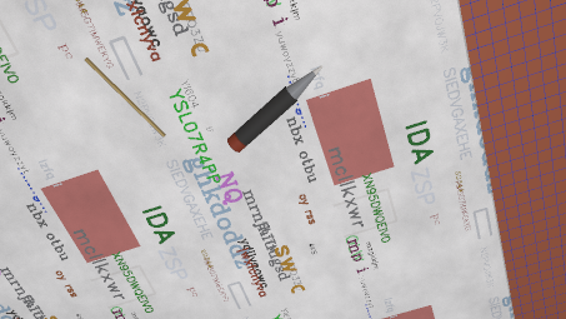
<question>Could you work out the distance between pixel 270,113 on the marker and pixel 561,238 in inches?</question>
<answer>53.7</answer>
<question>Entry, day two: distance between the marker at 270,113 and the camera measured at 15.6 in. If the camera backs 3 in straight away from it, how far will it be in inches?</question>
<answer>18.6</answer>
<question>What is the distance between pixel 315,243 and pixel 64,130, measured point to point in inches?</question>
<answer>9.6</answer>
